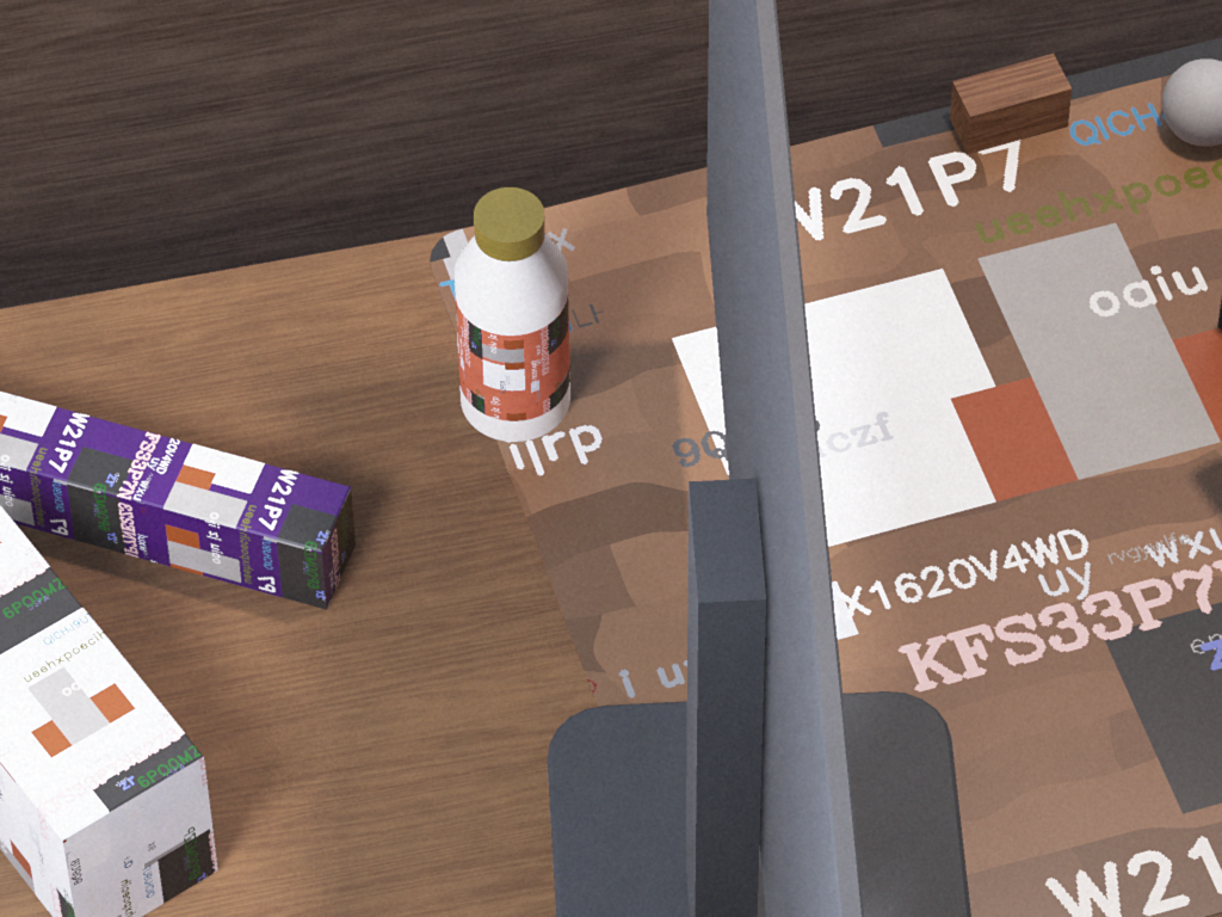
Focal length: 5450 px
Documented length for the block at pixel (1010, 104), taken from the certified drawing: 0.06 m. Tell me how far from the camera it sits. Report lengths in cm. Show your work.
Real size ~ 6.0 cm, as given
Opposite edges: (951, 120), (1070, 87)
Size in the image = sqrt((1070 - 951)**2 + (120 - 87)**2) = 123 px
Distance = focal length * real size / size in the image = 5450 * 6.0 / 123 = 265.9 cm
